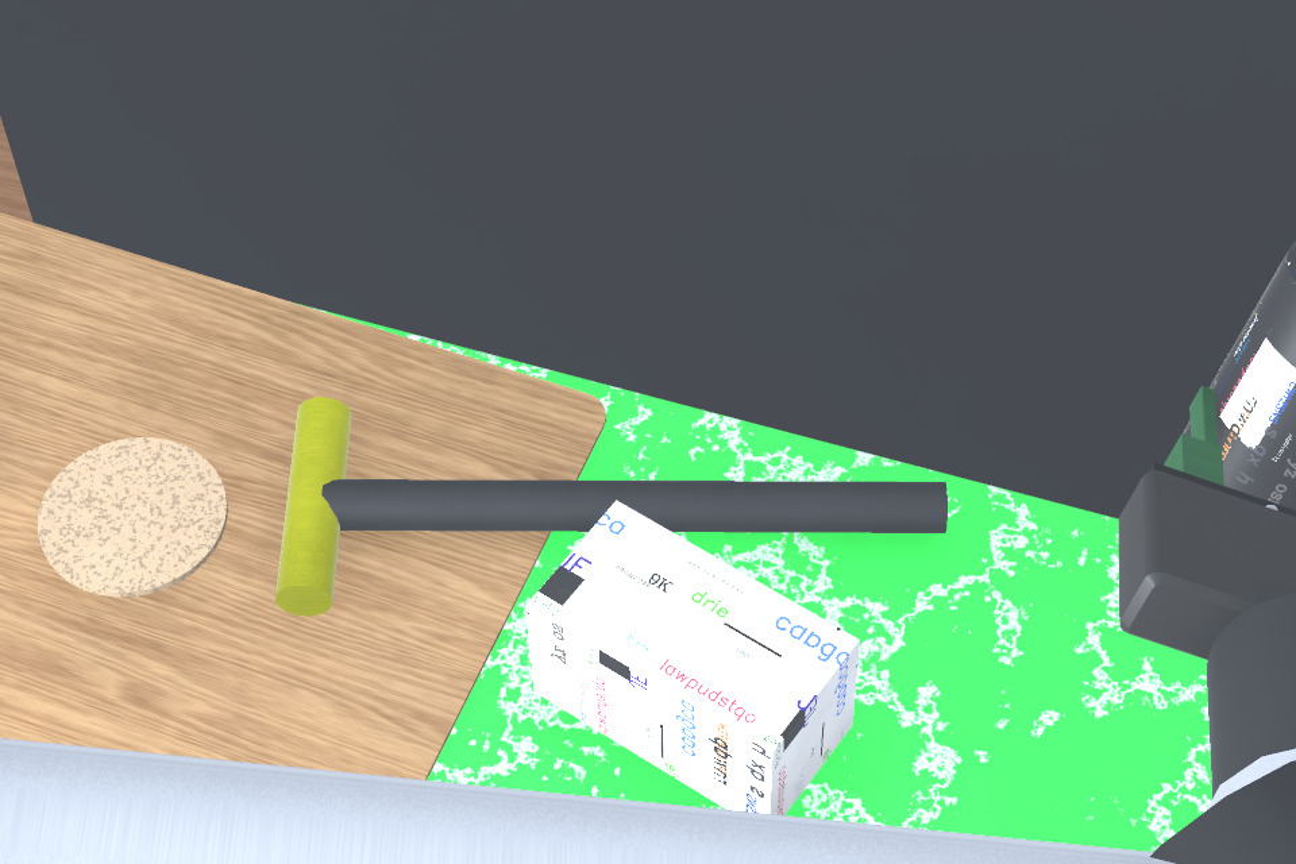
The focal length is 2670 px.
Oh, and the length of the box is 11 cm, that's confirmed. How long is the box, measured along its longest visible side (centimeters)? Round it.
11 cm.
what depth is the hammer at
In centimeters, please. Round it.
93 cm.
